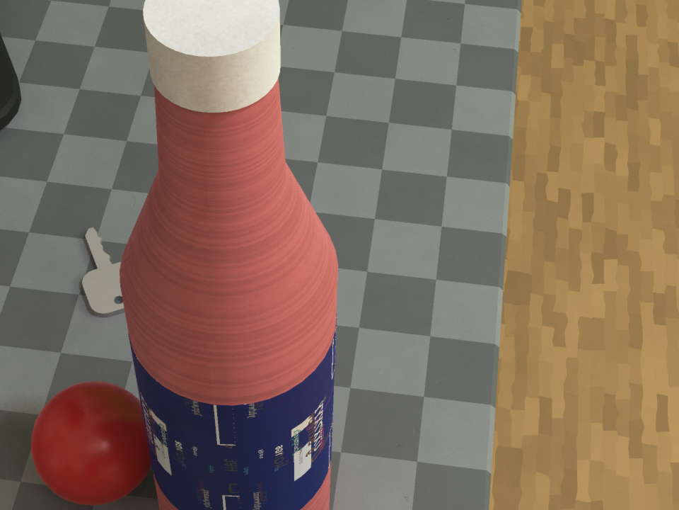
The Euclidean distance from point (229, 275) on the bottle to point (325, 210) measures 23cm.
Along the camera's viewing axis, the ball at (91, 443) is 44cm out.
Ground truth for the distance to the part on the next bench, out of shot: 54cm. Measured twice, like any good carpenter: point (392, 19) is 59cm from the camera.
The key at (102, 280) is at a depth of 49cm.
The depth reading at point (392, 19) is 59cm.
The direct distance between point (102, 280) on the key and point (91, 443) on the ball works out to 10cm.
